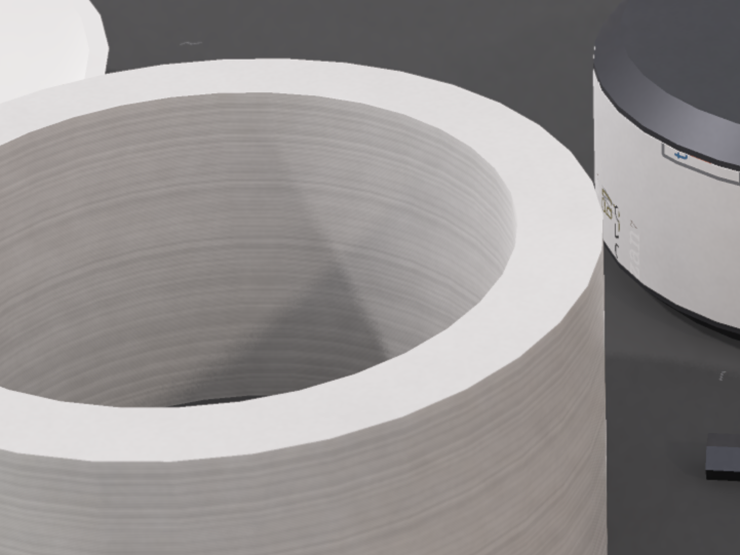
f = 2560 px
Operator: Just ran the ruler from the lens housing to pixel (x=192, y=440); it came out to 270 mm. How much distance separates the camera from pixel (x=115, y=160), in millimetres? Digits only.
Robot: 343
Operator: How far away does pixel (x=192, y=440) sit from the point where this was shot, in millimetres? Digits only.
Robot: 270
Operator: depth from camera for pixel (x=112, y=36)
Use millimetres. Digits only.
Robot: 473
